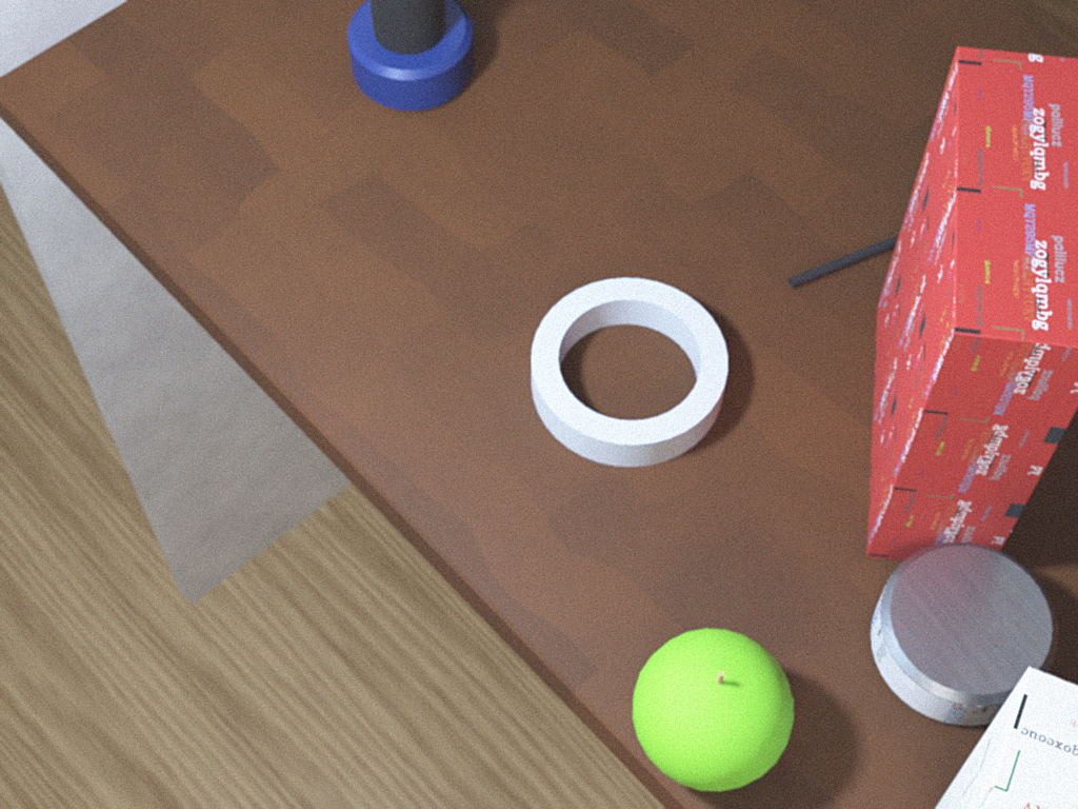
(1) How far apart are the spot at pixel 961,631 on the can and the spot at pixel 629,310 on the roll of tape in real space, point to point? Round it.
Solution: Just about 25 centimeters.
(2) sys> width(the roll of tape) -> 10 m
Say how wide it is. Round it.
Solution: It looks closer to 10 centimeters, so I'd double-check that 10 m.
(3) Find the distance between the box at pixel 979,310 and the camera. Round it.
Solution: Approximately 69 centimeters.
